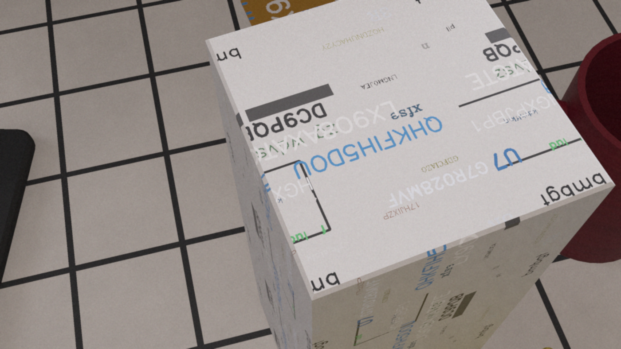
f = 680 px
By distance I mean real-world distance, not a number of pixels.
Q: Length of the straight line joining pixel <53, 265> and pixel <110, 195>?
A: about 45 mm
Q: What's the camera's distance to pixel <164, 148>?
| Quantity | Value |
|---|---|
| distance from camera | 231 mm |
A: 231 mm
